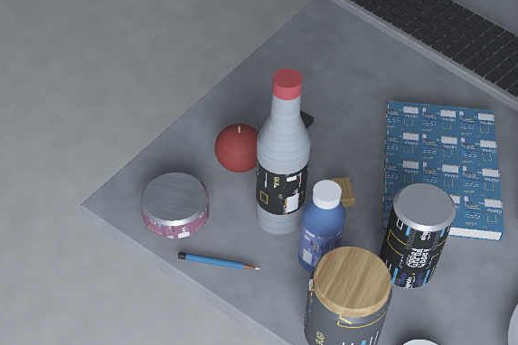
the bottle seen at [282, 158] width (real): 5.8cm.
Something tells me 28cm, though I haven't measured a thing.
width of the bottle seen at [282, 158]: 5.8cm.
